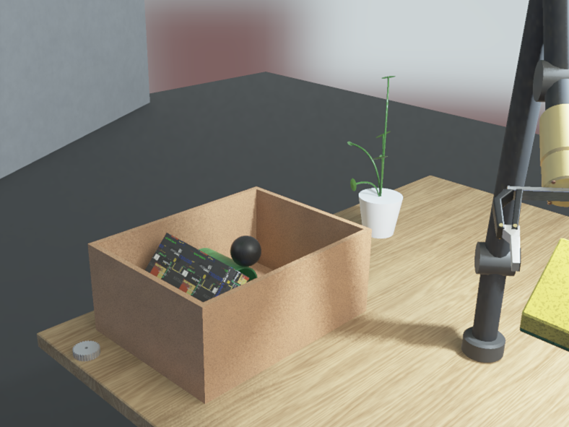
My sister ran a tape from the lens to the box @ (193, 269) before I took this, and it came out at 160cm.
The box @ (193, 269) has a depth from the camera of 160cm.
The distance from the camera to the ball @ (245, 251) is 166.2cm.
